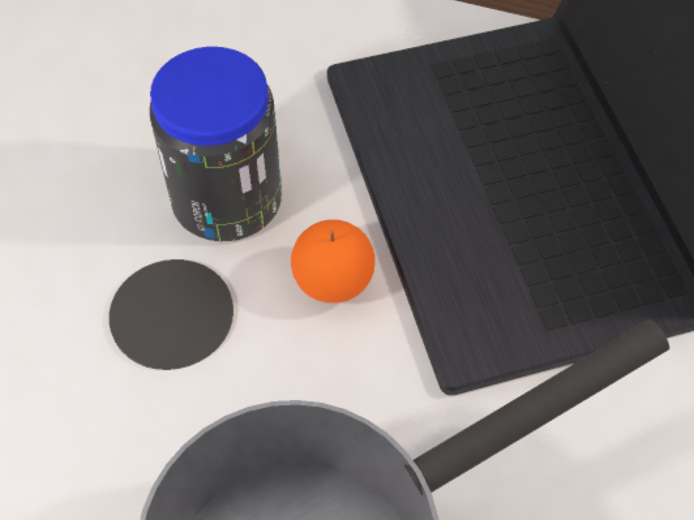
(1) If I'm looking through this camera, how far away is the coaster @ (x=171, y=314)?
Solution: 30.4 in.
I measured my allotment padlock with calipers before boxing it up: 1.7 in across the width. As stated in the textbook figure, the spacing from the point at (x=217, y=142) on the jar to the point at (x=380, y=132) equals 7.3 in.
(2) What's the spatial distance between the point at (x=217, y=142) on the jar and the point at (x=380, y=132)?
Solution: 7.3 in.
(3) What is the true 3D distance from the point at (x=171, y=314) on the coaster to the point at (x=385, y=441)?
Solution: 8.7 in.
